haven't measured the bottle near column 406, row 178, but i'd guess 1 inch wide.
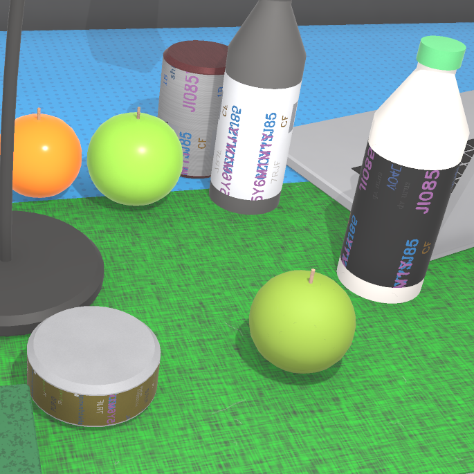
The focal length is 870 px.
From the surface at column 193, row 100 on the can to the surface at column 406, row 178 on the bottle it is 8.9 inches.
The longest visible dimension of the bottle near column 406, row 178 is 7.9 inches.
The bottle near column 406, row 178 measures 2.6 inches across.
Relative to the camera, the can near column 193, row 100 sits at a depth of 30.1 inches.
